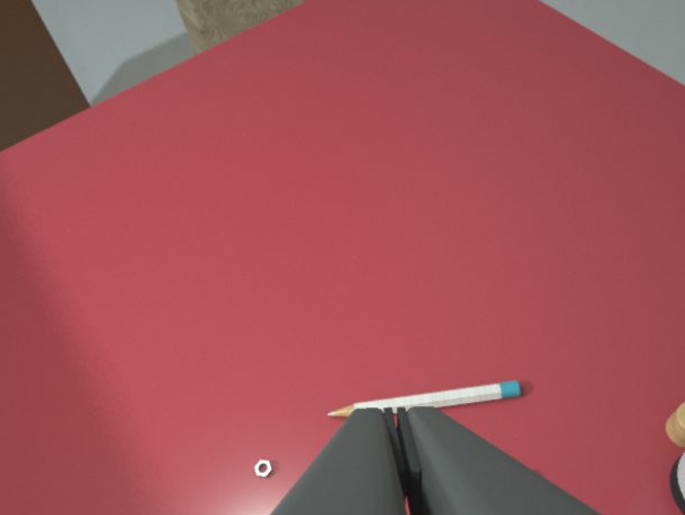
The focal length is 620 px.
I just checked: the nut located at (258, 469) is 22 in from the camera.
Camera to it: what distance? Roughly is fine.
22 in.
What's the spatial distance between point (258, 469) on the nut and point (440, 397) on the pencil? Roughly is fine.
7 in.
